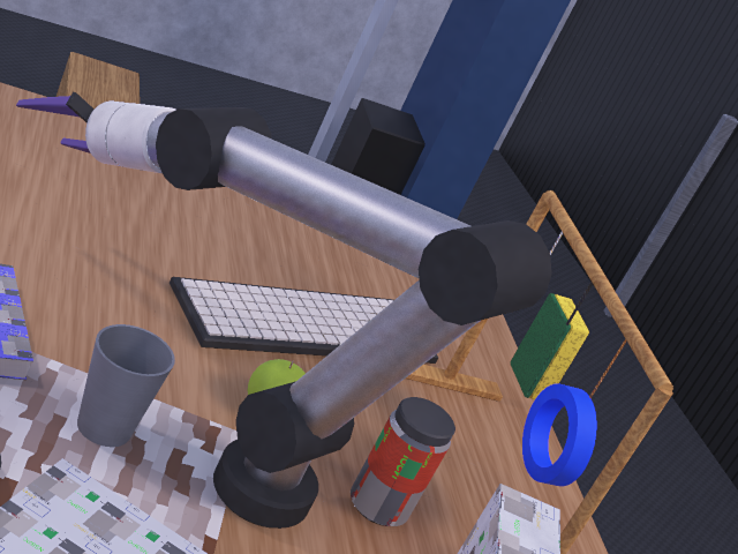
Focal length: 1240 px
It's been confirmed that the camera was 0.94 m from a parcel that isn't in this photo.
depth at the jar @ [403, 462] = 1.31 m.
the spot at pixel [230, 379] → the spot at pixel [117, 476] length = 0.25 m.
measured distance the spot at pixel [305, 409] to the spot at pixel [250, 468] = 0.11 m.
